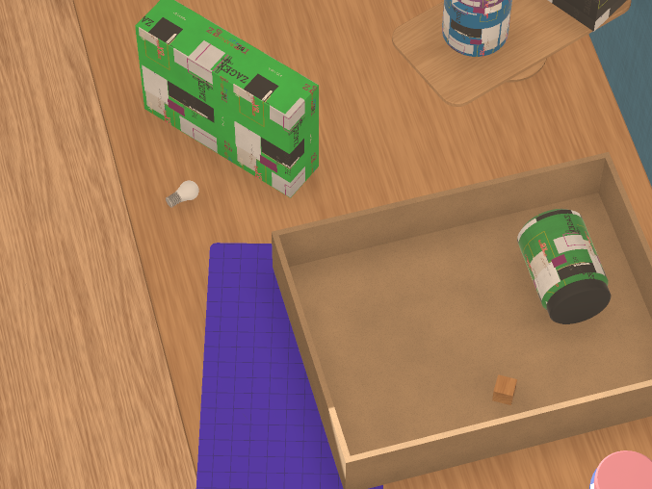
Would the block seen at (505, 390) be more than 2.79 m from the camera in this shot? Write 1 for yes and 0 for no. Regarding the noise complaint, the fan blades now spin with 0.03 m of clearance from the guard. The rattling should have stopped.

0

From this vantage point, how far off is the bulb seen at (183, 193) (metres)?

2.57 m, roughly.

